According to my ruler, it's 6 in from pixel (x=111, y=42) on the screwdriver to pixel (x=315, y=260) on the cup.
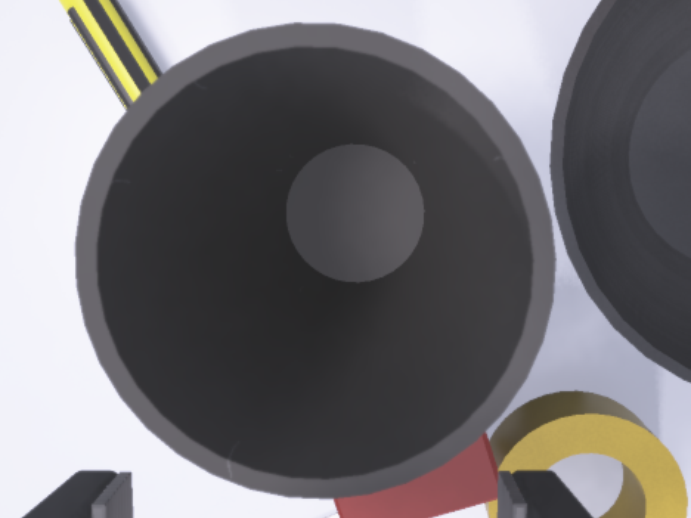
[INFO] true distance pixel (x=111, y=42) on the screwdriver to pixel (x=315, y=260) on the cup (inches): 6
